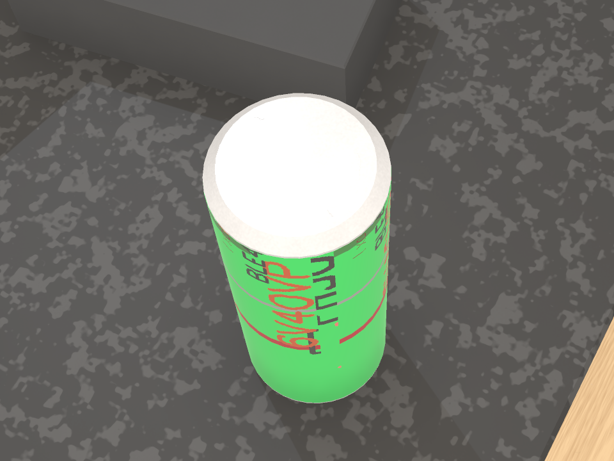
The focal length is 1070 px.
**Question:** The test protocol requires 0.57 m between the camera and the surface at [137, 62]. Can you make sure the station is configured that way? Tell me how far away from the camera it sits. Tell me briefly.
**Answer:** 0.48 m, roughly.

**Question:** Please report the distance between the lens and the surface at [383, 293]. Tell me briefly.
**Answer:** Around 0.35 m.

